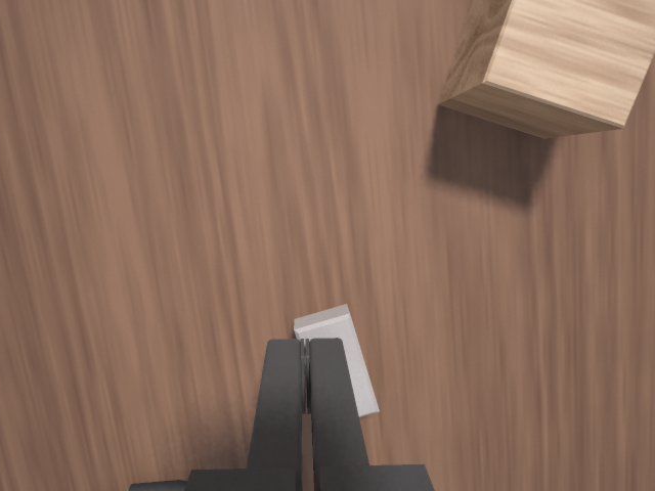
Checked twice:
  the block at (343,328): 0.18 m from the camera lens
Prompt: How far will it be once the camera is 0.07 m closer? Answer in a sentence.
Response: It works out to 0.11 m.

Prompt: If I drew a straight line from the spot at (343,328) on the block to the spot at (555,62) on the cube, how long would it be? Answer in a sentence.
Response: The spot at (343,328) on the block and the spot at (555,62) on the cube are 0.117 m apart.

